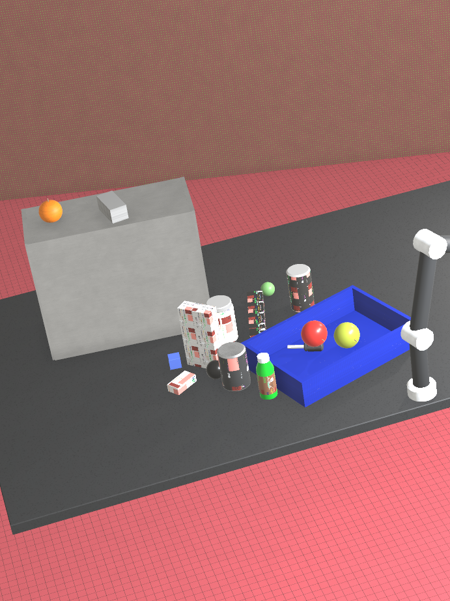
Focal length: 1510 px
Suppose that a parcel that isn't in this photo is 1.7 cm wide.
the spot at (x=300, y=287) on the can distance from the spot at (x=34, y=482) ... 93 cm.
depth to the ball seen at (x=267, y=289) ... 424 cm.
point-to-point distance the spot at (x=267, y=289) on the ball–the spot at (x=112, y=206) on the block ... 54 cm.
